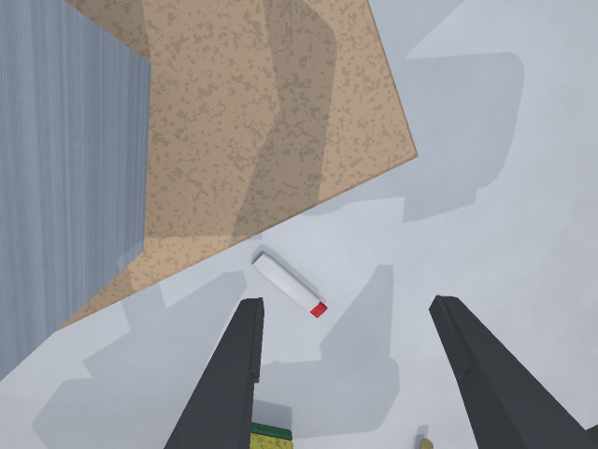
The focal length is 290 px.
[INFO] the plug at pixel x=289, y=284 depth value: 14.9 cm
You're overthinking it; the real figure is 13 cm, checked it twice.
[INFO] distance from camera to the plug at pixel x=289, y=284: 13 cm
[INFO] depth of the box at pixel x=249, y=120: 4.7 cm
